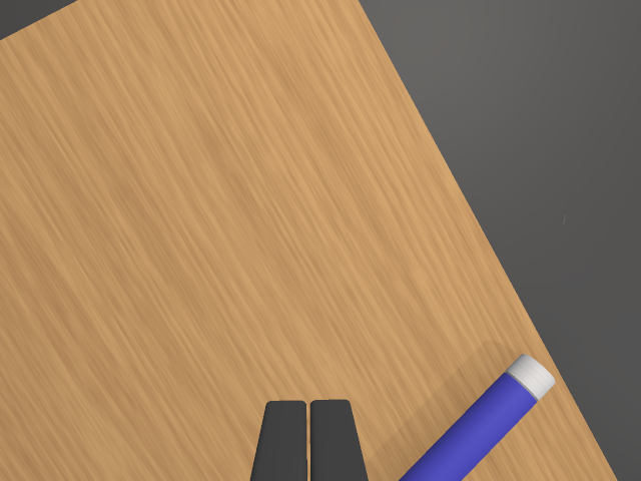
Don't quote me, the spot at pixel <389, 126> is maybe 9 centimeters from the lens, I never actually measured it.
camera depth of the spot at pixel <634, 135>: 24.1 centimeters
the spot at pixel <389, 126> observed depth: 22.8 centimeters
